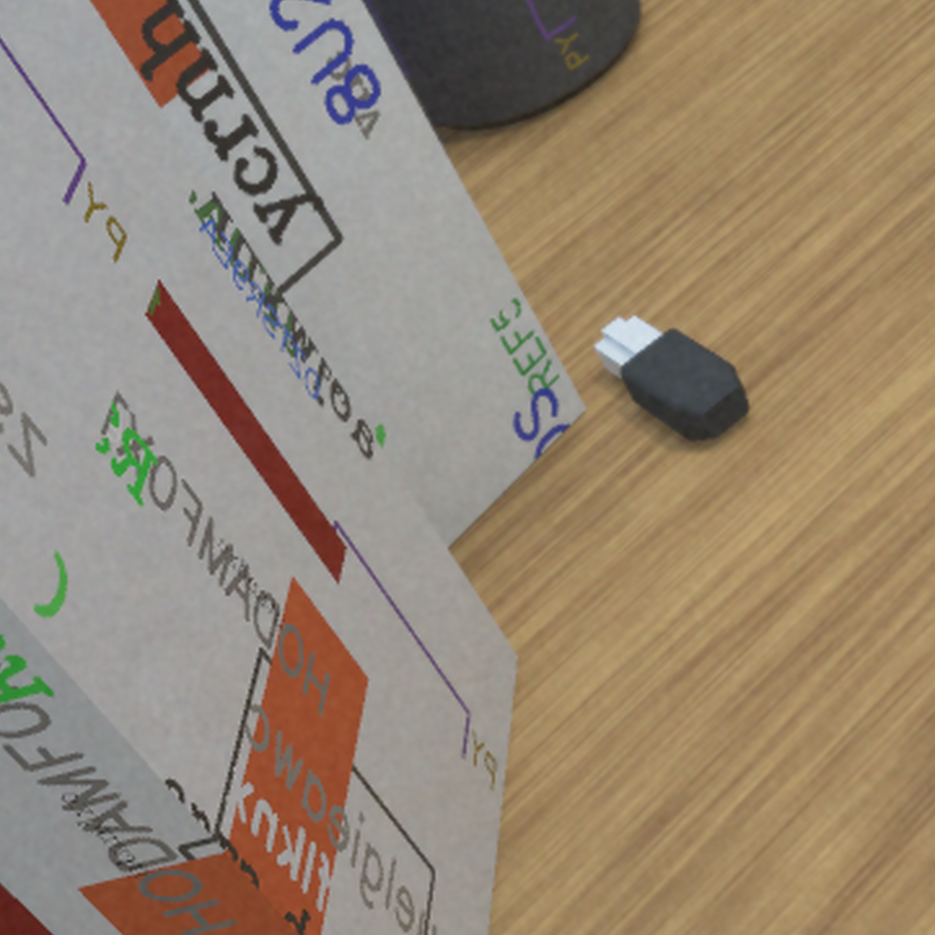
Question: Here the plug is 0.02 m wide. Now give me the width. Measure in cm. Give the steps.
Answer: Actual span ~ 2.0 cm (your figure)
Answer: 2.0 cm
